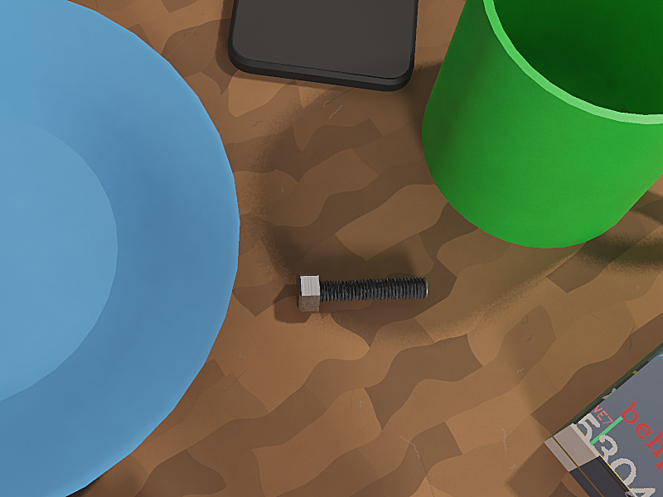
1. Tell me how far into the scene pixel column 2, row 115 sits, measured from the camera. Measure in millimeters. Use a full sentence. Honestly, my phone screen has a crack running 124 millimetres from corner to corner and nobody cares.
The distance from the camera to pixel column 2, row 115 is 357 millimetres.
